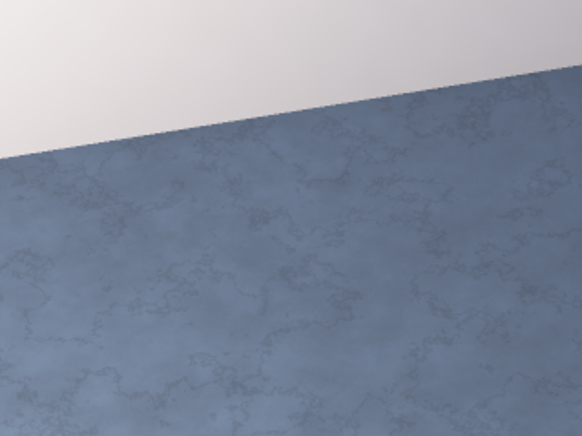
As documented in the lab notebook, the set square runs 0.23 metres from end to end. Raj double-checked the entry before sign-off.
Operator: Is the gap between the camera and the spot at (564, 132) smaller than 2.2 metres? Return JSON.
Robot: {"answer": false}
